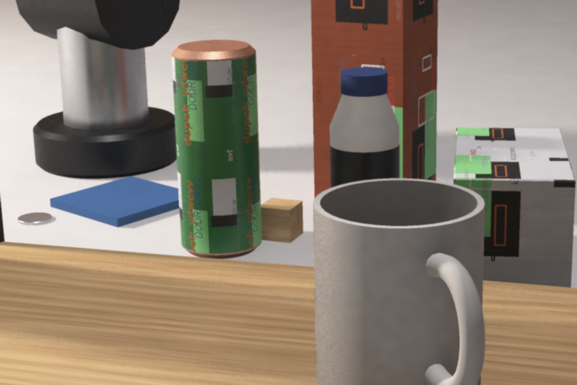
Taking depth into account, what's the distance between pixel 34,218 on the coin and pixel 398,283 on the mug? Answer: Roughly 429mm in a straight line.
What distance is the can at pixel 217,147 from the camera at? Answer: About 764mm from the camera.
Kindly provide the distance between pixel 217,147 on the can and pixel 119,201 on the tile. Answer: It's about 157mm.
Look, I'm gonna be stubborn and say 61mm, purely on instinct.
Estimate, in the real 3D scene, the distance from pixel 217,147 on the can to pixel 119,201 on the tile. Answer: About 157mm.
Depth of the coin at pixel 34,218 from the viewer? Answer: Around 874mm.
